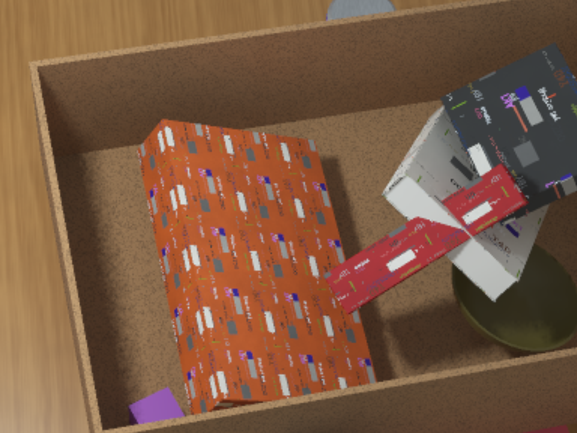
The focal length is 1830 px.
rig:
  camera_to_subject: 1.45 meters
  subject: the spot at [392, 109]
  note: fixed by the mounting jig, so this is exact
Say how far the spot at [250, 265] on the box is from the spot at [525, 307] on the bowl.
About 0.22 meters
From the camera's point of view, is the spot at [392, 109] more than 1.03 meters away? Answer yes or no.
Yes
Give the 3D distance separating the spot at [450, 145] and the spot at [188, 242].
About 0.21 meters
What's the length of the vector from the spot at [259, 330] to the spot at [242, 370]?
About 0.04 meters
